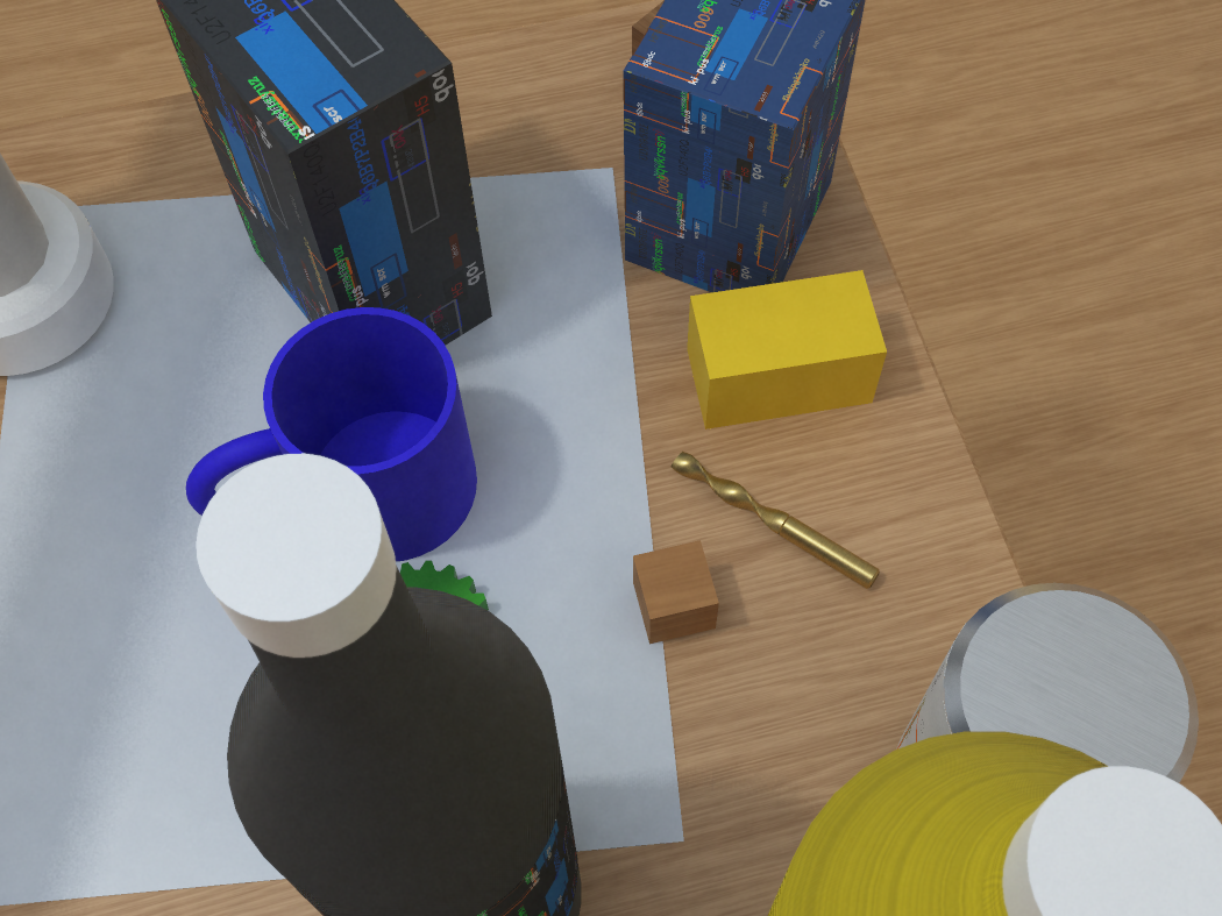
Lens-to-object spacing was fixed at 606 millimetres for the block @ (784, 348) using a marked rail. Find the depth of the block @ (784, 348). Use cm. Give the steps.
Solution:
Depth ≈ 60.6 cm (from the question)
So the depth is 60.6 cm.
